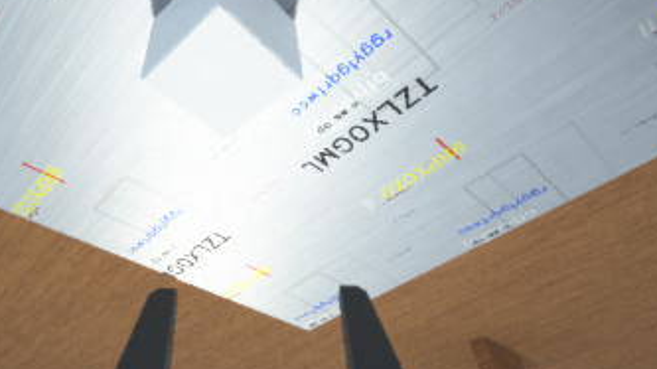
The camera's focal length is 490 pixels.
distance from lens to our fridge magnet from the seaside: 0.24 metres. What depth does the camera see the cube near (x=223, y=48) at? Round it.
0.17 metres
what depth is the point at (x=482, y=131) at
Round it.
0.28 metres
